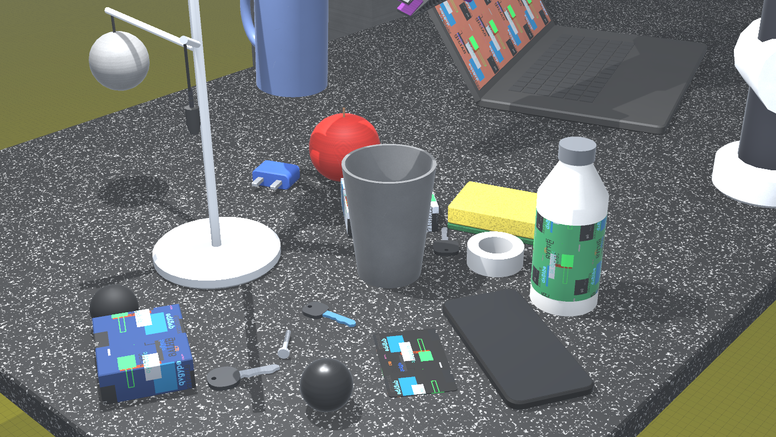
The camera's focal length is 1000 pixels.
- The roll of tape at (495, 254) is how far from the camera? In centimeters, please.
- 91.6 centimetres.
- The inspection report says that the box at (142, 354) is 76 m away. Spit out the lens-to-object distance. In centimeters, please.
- About 76.5 centimetres, going by the photo. Is 76 m a typo?
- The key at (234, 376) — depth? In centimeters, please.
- 78 centimetres.
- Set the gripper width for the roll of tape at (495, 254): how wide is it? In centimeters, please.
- 5.2 centimetres.
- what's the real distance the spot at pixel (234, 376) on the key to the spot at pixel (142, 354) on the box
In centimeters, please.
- 7.2 centimetres.
